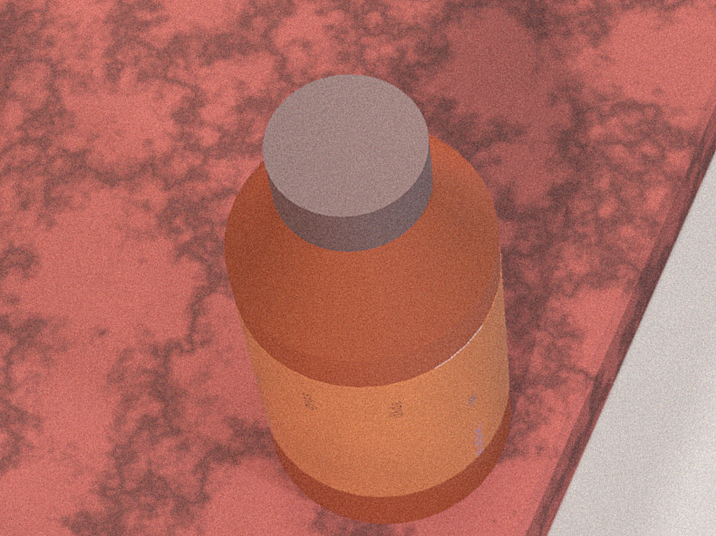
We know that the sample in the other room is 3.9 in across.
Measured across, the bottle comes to 2 in.
